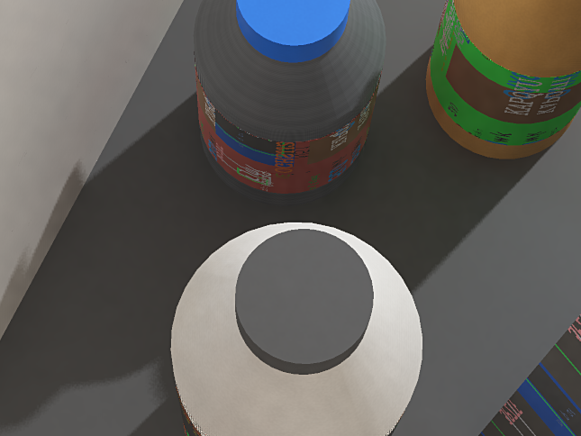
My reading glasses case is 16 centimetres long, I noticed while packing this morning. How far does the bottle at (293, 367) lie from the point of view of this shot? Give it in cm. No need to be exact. 40 centimetres
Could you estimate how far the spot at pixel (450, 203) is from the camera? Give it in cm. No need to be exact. 59 centimetres
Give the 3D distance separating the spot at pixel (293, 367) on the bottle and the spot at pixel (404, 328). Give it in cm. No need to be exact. 5 centimetres
